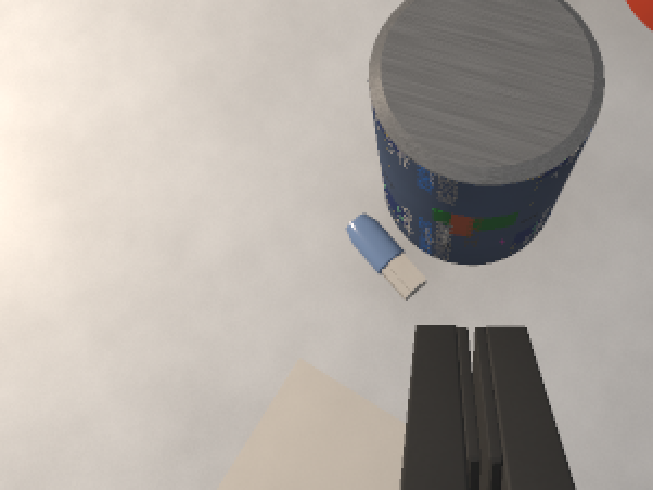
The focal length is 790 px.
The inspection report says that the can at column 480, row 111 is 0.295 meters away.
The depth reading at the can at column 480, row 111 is 0.295 meters.
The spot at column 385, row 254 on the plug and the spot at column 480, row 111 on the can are 0.132 meters apart.
